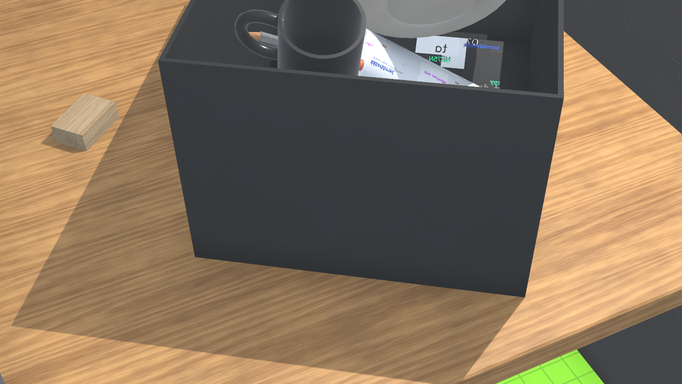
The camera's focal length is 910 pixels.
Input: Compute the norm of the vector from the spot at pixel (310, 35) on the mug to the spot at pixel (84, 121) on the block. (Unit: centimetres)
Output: About 31cm apart.
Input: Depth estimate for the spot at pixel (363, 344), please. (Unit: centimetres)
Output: Looks like 76cm.
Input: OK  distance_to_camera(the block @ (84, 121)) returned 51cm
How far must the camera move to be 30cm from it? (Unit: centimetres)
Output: It works out to 21cm.
